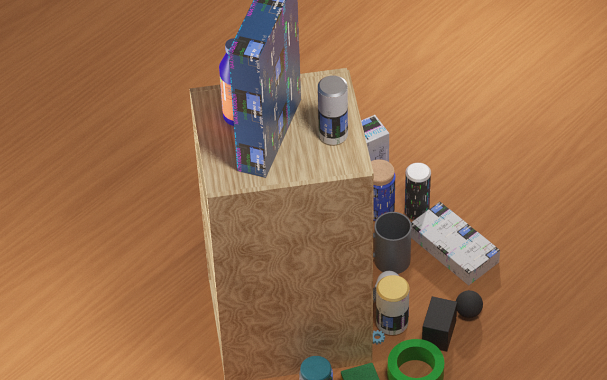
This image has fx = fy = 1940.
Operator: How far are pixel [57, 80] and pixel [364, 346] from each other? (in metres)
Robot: 1.05 metres
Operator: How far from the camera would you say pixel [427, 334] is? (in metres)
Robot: 3.89 metres
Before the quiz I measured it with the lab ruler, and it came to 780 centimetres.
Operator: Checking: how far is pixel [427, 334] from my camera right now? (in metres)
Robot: 7.8 metres
